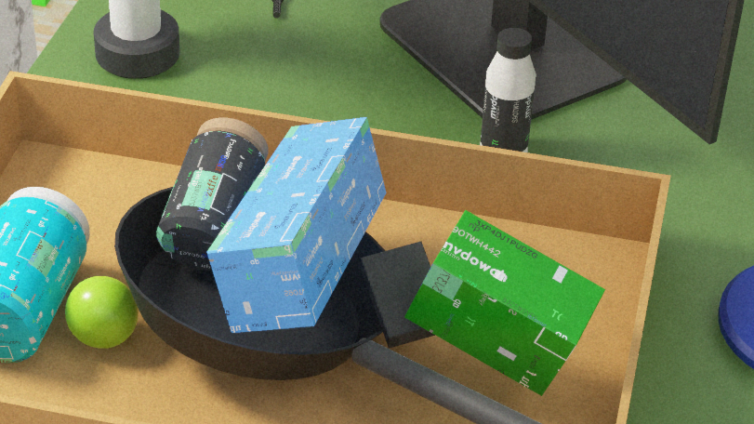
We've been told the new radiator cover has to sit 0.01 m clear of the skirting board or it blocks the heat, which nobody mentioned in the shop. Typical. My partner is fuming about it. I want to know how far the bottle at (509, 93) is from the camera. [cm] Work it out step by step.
True size ≈ 4.4 cm
Opposite edges: (485, 86), (534, 91)
Apparent size = √((534 − 485)² + (91 − 86)²) = 49 px
Focal length ≈ 1900 px
Distance = focal length × true size ÷ apparent size = 1900 × 4.4 ÷ 49 = 170.6 cm
